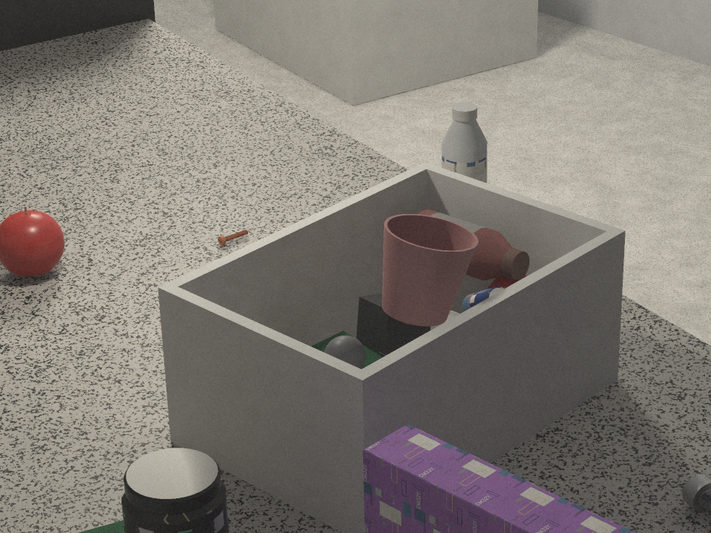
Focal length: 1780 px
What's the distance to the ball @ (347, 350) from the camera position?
1.67 m

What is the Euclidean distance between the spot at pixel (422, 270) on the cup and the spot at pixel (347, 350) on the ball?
0.11 m

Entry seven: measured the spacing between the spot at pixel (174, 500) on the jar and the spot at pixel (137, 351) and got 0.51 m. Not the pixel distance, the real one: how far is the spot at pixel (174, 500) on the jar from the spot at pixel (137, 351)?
0.51 m

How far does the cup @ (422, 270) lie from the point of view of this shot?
1.64 m

